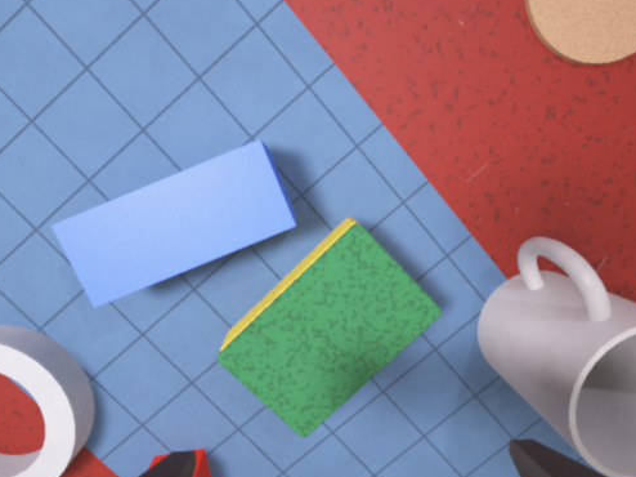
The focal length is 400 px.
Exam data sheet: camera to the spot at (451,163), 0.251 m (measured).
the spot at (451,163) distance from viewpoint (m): 0.251
